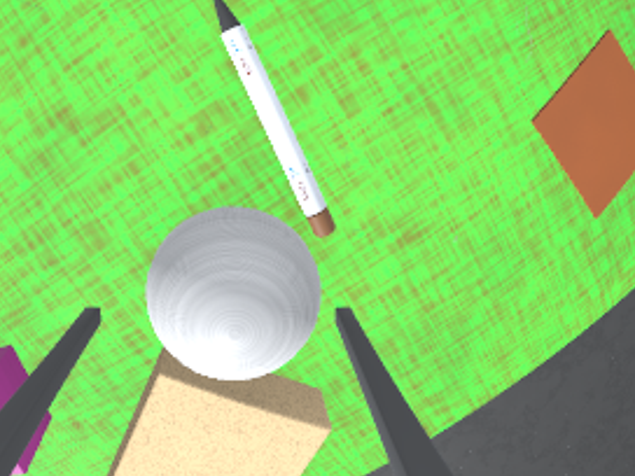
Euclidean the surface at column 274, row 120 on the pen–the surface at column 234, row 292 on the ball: 7.5 centimetres
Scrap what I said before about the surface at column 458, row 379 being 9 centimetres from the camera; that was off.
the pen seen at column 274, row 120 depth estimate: 19.6 centimetres
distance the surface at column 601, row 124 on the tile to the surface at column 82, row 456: 33 centimetres
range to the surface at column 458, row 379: 26.5 centimetres
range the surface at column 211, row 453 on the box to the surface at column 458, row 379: 13.6 centimetres
